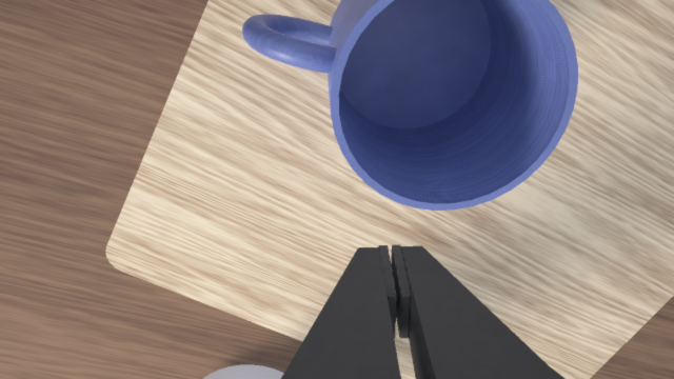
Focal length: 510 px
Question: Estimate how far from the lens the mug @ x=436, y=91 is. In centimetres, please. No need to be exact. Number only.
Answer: 27

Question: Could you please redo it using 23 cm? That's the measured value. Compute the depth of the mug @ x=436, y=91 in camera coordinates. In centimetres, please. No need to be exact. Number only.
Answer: 23

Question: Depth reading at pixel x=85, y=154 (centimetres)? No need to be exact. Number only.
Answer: 24

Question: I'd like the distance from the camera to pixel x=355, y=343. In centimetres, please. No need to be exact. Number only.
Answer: 7

